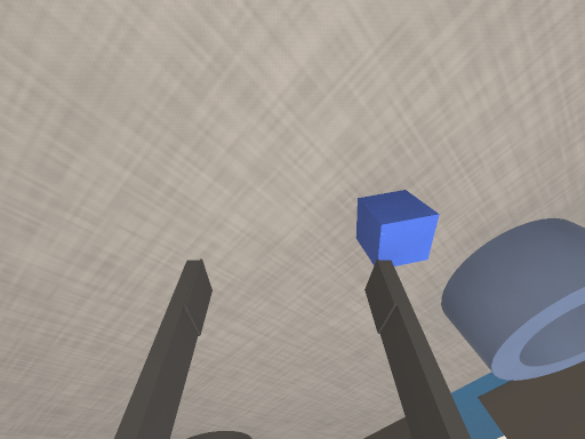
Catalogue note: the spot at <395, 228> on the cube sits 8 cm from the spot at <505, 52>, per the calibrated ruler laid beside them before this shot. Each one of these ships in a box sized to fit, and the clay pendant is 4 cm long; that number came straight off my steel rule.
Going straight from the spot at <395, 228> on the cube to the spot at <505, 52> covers 8 cm.
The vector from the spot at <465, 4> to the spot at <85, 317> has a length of 22 cm.
